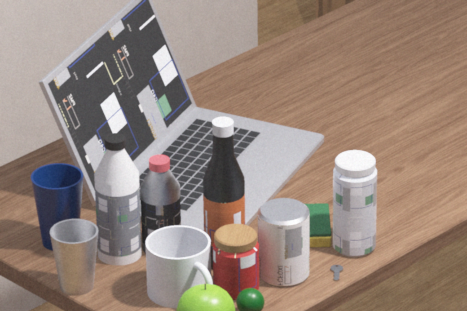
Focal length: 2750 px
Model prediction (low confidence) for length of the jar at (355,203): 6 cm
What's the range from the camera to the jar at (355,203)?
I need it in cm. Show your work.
Actual size ≈ 15.7 cm
Edges: (353, 256), (355, 150)
Size in pixels = √((355 - 353)² + (256 - 150)²) = 106 px
Distance = focal length · actual size / size in pixels = 2750 · 15.7 / 106 = 407.3 cm
